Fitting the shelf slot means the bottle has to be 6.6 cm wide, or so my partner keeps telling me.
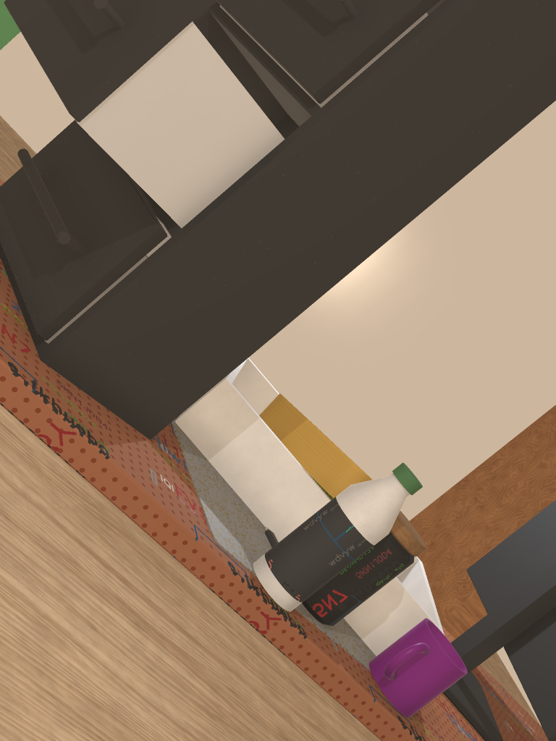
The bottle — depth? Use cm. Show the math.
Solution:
Physical size ≈ 5.7 cm
Opposite edges: (321, 509), (359, 556)
Size in the image = √((359 - 321)² + (556 - 509)²) = 60 px
Focal length ≈ 1020 px
Depth = focal length × physical size / size in the image = 1020 × 5.7 / 60 = 96.9 cm
